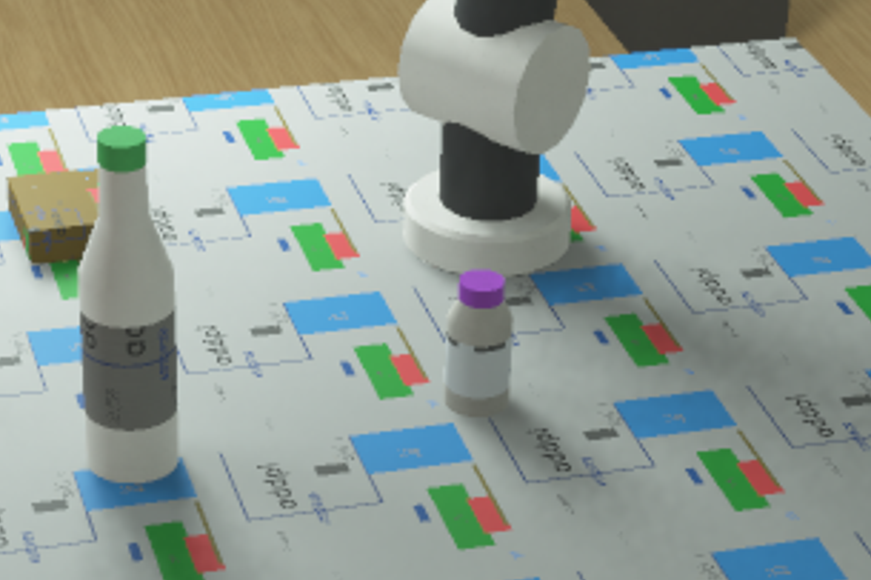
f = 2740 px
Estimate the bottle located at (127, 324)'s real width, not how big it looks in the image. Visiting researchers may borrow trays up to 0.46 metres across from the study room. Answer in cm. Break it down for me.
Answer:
Distance ≈ 170.2 cm
Endpoints: (82, 306), (173, 302)
Apparent span = √((173 − 82)² + (306 − 302)²) = 91 px
Physical span = distance × apparent span / focal length = 170.2 × 91 / 2740 = 5.7 cm
